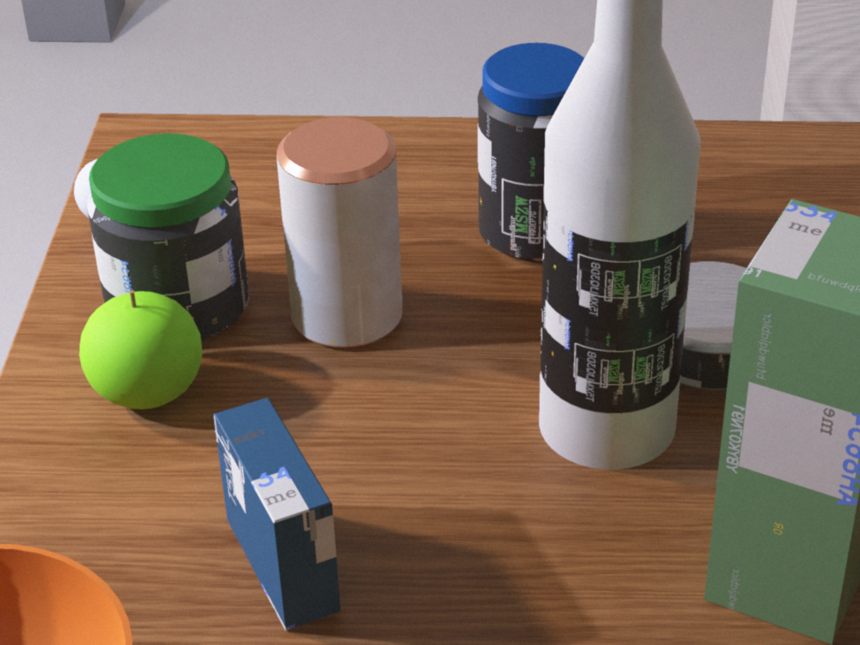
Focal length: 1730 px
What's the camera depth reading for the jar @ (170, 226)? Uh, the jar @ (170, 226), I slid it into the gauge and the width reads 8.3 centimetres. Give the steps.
Physical span = 8.3 cm (as stated)
Edges: (94, 246), (241, 229)
Apparent span = sqrt((241 - 94)^2 + (246 - 229)^2) = 148 px
Depth = focal length * physical span / apparent span = 1730 * 8.3 / 148 = 97.0 cm
